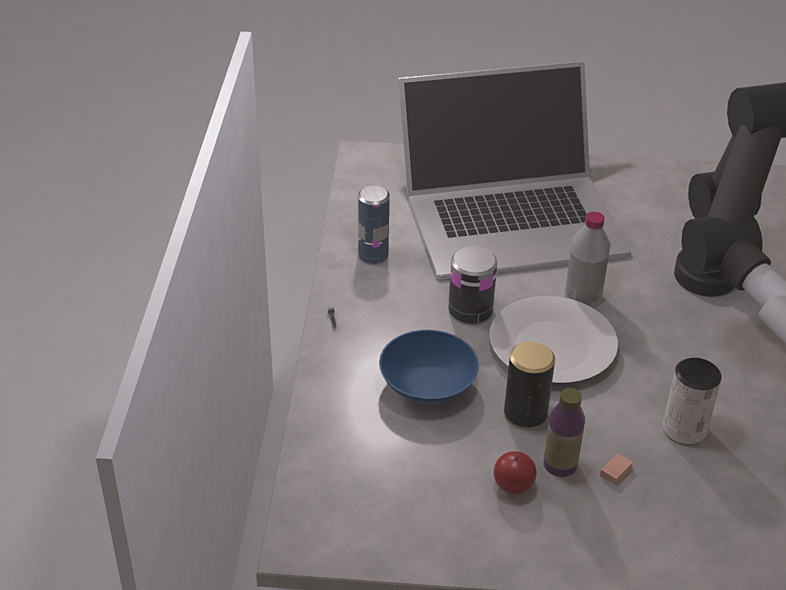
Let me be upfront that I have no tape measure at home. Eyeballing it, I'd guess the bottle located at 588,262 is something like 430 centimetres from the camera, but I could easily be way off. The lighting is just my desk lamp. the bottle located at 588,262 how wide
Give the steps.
Distance ~ 202.4 cm
Endpoints: (569, 255), (607, 262)
Size in the image = sqrt((607 - 569)**2 + (262 - 255)**2) = 39 px
Focal length ~ 1250 px
Actual size = distance * size in the image / focal length = 202.4 * 39 / 1250 = 6.3 cm
